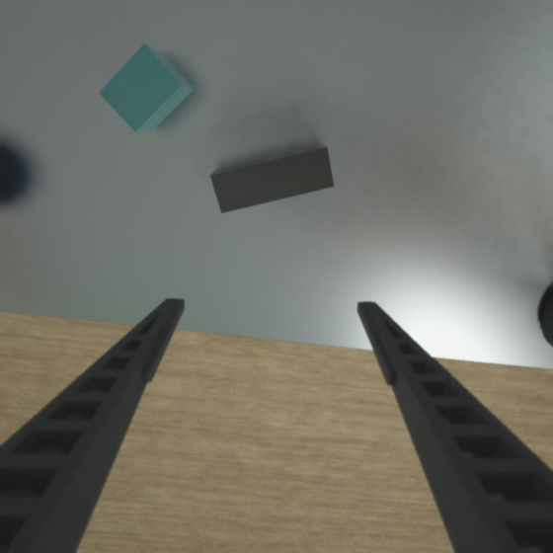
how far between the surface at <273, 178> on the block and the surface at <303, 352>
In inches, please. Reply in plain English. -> The surface at <273, 178> on the block and the surface at <303, 352> are 48.7 inches apart.
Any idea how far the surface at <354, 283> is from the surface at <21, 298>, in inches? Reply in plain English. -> In the real scene, the surface at <354, 283> and the surface at <21, 298> are separated by 12.7 inches, point to point.
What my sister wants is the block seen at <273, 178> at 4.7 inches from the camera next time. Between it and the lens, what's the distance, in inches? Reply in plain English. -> The depth of the block seen at <273, 178> is 11.9 inches.
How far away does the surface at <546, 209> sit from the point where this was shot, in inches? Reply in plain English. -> The camera sees the surface at <546, 209> at a depth of 13.7 inches.
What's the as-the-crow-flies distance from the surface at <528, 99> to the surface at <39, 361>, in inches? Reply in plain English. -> Straight-line distance, the surface at <528, 99> to the surface at <39, 361>: 65.9 inches.
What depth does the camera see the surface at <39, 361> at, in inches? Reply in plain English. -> The range from the camera to the surface at <39, 361> is 58.1 inches.
